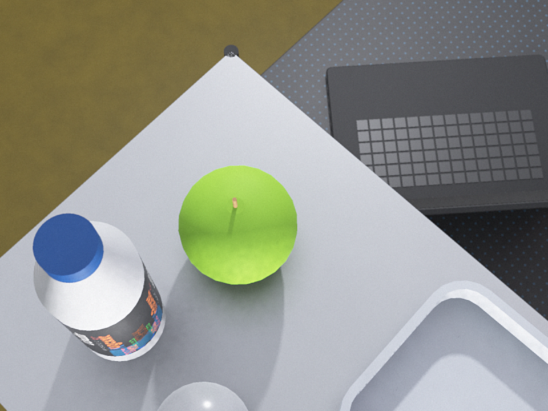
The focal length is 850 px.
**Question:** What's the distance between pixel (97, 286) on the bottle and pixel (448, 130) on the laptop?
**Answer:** 0.945 m.

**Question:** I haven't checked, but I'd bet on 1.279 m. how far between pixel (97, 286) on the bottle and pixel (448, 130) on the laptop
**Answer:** 0.945 m.

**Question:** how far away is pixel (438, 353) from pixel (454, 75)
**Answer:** 0.86 m.

